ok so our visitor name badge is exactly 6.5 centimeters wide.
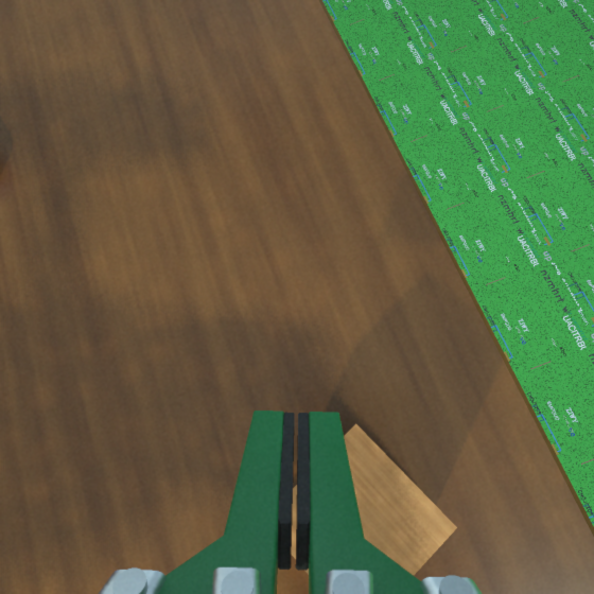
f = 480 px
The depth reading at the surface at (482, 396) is 15 centimeters.
